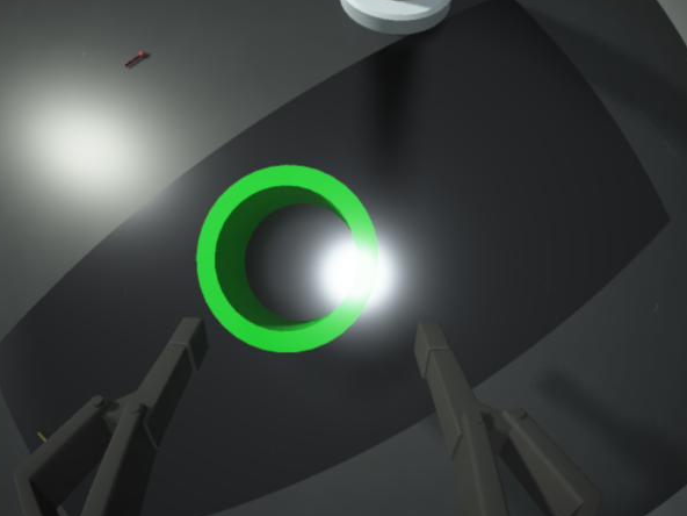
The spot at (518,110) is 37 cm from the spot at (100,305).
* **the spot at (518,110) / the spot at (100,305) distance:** 37 cm
